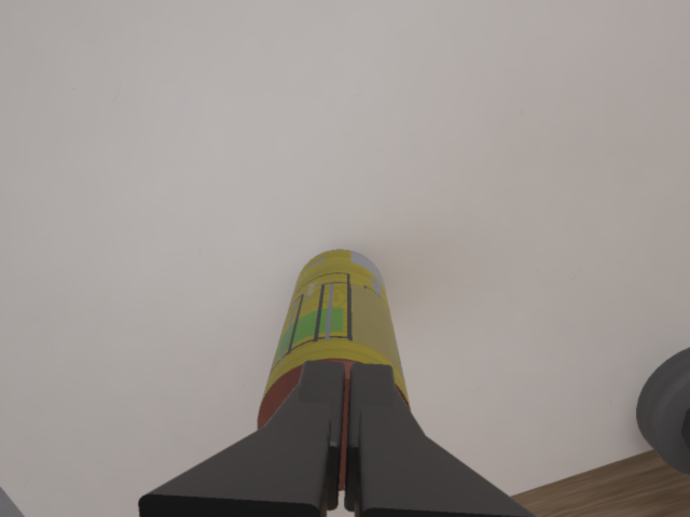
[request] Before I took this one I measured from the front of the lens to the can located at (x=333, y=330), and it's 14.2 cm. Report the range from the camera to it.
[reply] 14.2 cm
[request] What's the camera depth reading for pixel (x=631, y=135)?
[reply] 21.1 cm
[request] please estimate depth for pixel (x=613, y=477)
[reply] 30.8 cm
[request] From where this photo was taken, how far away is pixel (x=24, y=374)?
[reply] 24.9 cm
